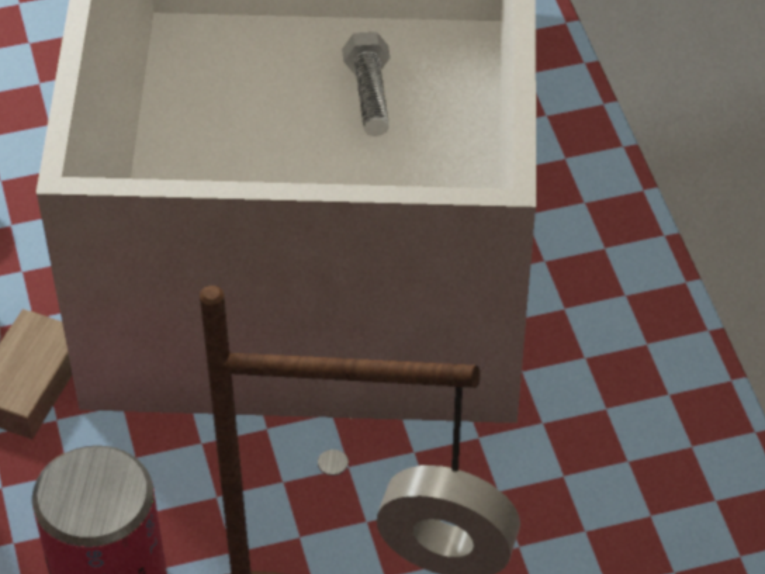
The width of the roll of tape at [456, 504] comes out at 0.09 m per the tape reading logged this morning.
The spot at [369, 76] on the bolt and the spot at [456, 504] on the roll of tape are 0.82 m apart.
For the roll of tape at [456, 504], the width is 0.09 m.
